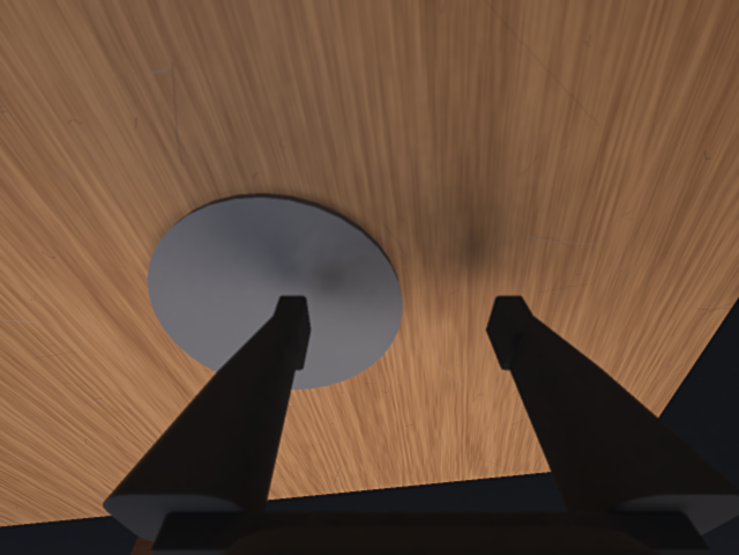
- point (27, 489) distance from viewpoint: 22 centimeters
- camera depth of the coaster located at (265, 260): 11.6 centimeters
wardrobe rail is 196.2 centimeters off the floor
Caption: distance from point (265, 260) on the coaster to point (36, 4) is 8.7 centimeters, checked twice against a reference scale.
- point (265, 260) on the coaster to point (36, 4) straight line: 8.7 centimeters
